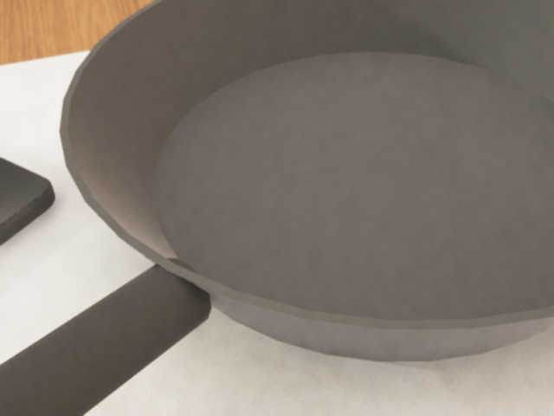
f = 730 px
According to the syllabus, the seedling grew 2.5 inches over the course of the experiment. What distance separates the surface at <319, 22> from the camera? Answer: 14.4 inches
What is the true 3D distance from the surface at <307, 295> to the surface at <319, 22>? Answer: 6.7 inches
